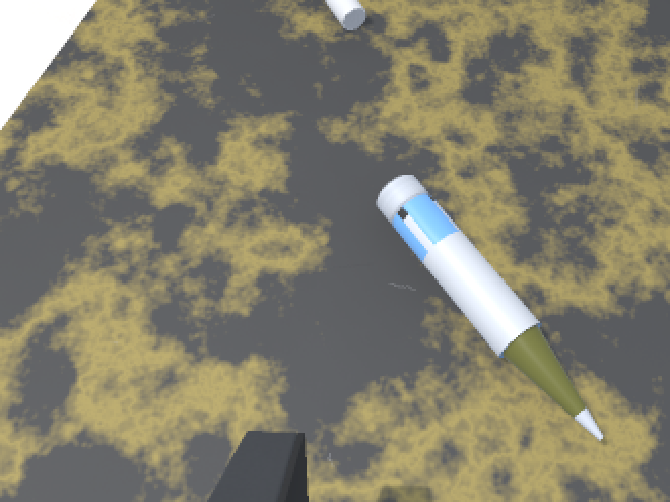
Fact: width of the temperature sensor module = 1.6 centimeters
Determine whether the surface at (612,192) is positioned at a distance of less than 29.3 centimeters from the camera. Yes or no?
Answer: yes
